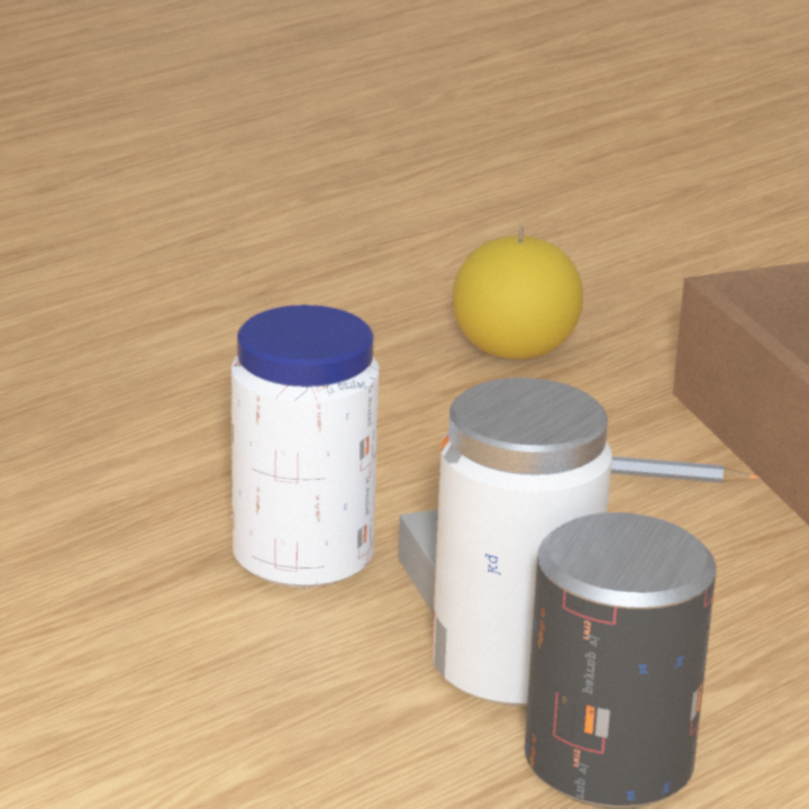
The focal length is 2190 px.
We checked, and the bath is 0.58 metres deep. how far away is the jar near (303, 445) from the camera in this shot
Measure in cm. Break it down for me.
Physical size ~ 14.2 cm
Endpoints: (305, 305), (305, 587)
Size in the image = 587 - 305 = 282 px
Distance = focal length * physical size / size in the image = 2190 * 14.2 / 282 = 110.3 cm
